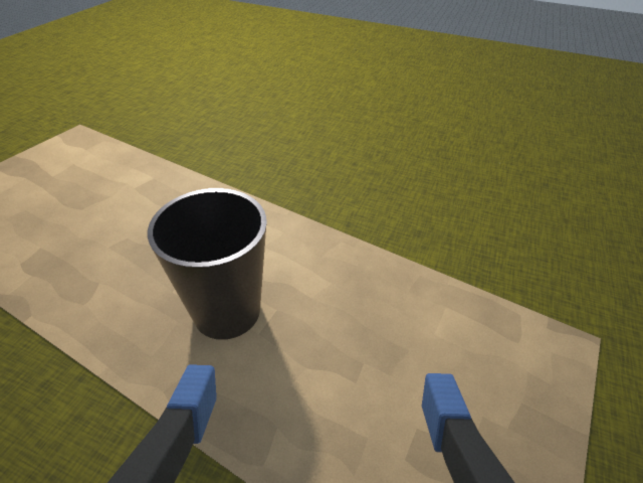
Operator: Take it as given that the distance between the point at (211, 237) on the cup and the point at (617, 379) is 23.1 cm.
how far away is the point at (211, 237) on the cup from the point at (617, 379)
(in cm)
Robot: 23.1 cm.
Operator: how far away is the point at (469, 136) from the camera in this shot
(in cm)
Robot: 40.2 cm.
